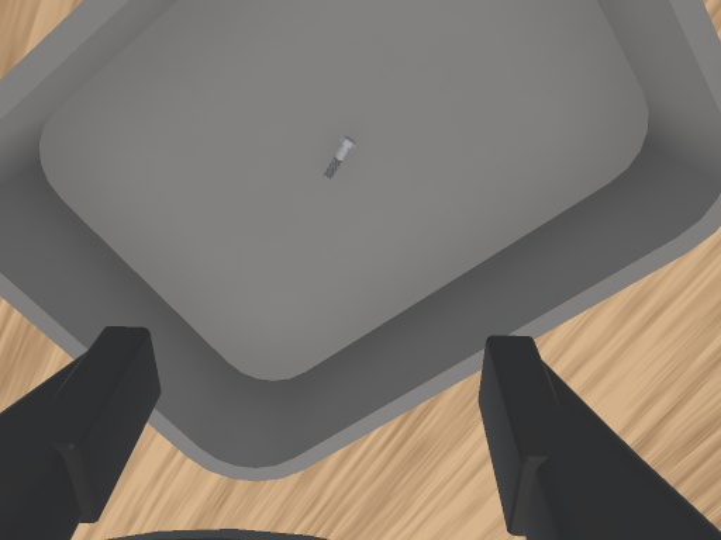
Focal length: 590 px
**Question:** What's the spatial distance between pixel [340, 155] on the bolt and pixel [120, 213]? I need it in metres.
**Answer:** 0.104

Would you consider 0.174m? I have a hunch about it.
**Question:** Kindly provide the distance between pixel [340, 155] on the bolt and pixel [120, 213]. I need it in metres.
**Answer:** 0.104

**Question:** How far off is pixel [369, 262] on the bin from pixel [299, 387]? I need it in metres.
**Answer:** 0.074

